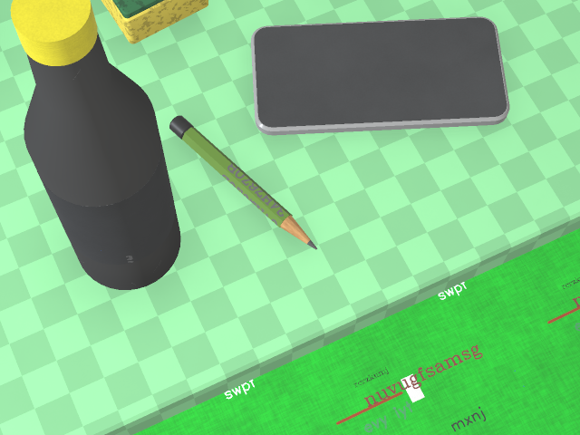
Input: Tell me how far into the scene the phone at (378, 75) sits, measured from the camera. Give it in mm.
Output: Looks like 654 mm.
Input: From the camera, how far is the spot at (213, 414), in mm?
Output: Around 1428 mm.
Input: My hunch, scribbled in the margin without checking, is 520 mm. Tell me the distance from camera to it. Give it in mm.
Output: Estimated at 1428 mm.
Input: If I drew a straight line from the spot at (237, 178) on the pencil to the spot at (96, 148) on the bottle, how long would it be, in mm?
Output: The distance is about 168 mm.
